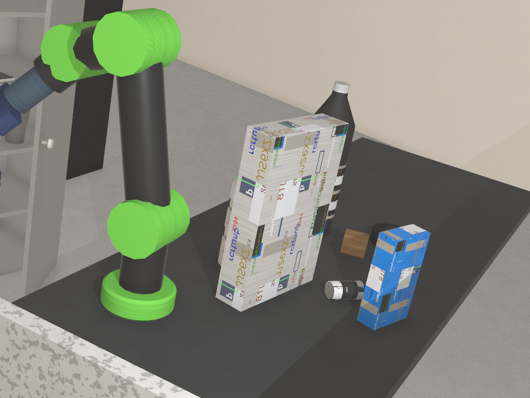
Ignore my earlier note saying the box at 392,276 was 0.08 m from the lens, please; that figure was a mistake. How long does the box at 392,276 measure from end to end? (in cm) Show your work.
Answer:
Distance from the camera ≈ 132.8 cm
Edges: (377, 328), (406, 226)
Size in pixels = sqrt((406 - 377)^2 + (328 - 226)^2) = 106 px
Focal length ≈ 810 px
Physical size = distance from the camera * size in pixels / focal length = 132.8 * 106 / 810 = 17.4 cm
